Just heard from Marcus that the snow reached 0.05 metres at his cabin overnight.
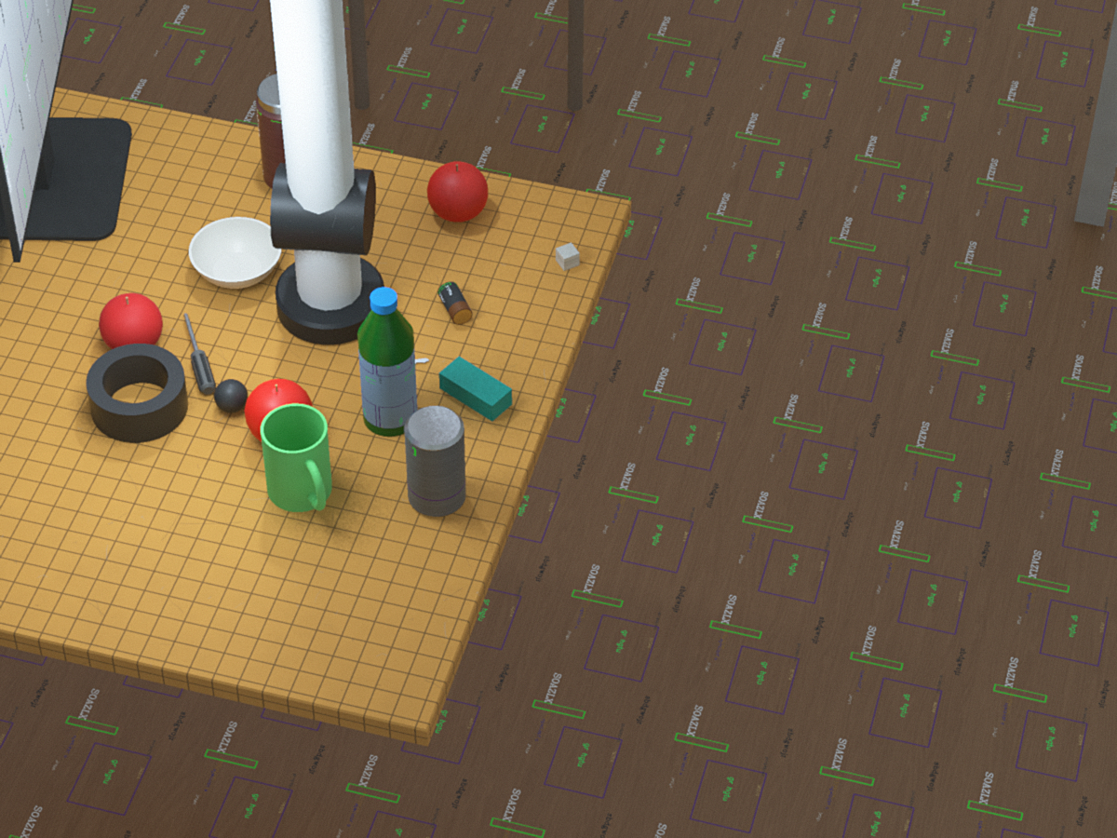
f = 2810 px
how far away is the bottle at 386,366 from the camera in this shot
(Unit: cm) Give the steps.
Real span ~ 6.2 cm
Edges: (360, 363), (414, 360)
Apparent span = sqrt((414 - 360)**2 + (363 - 360)**2) = 54 px
Depth = focal length * real span / apparent span = 2810 * 6.2 / 54 = 322.6 cm
